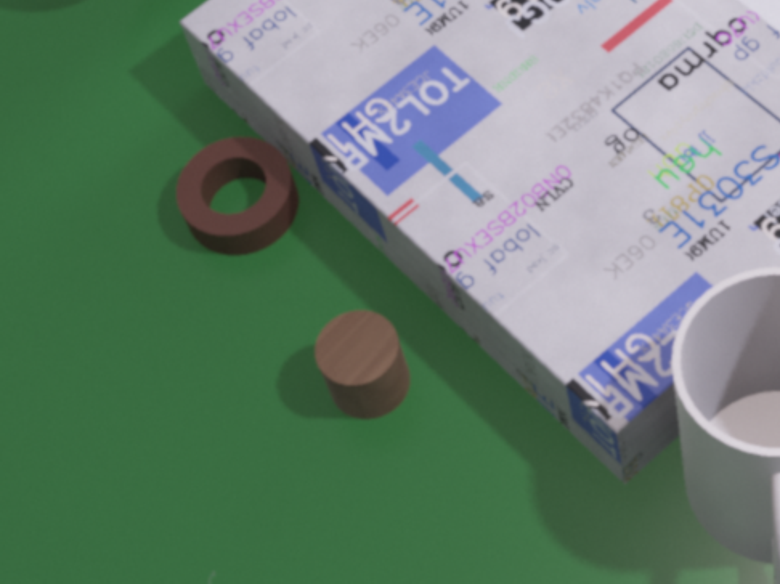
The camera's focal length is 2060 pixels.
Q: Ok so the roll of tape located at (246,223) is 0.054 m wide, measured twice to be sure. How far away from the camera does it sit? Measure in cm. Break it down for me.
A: Real size ≈ 5.4 cm, as given
Edges: (186, 222), (289, 170)
Apparent size = sqrt((289 - 186)^2 + (222 - 170)^2) = 115 px
Depth = focal length * real size / apparent size = 2060 * 5.4 / 115 = 96.7 cm
